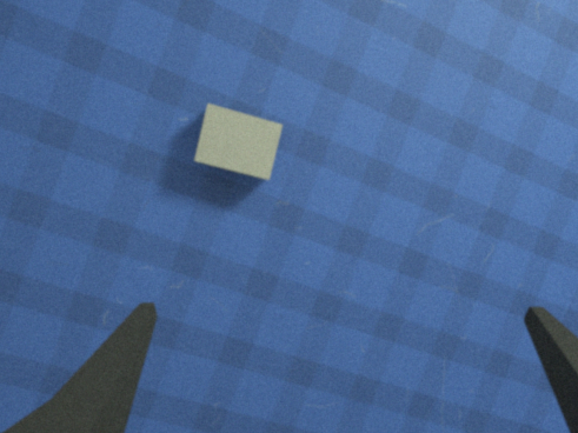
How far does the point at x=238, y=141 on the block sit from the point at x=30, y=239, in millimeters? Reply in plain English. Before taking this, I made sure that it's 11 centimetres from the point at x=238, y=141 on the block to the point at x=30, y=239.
From the point at x=238, y=141 on the block to the point at x=30, y=239 it is 110 mm.
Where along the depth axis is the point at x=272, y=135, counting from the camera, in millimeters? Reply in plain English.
Along the camera's viewing axis, the point at x=272, y=135 is 216 mm out.
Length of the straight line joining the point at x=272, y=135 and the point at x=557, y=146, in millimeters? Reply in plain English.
The direct distance between the point at x=272, y=135 and the point at x=557, y=146 works out to 173 mm.
